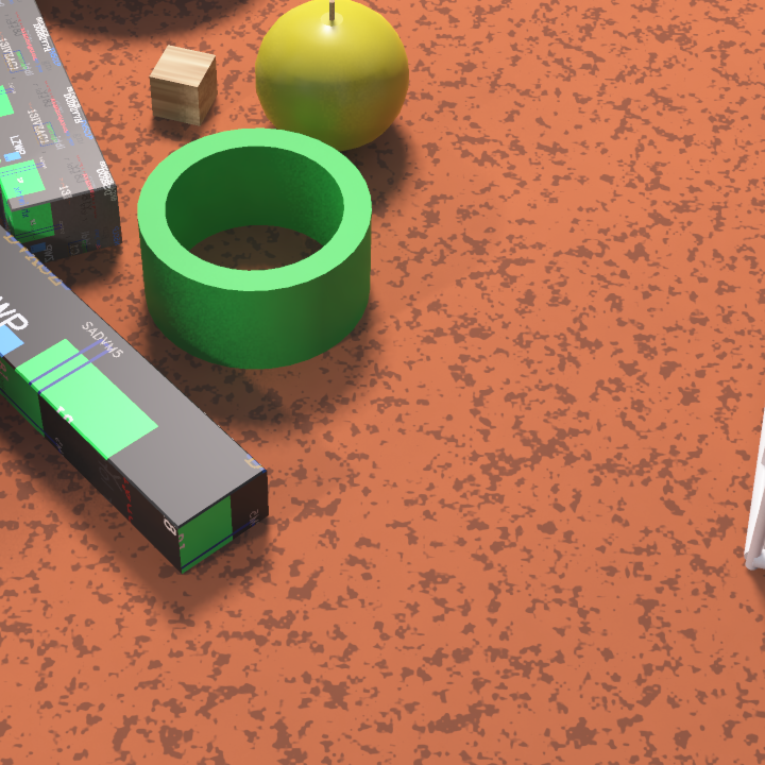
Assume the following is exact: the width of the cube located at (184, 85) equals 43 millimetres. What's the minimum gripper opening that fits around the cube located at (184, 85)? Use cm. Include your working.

Physical size ~ 4.3 cm (from the question)
There's nothing to calculate: the width is 4.3 cm.
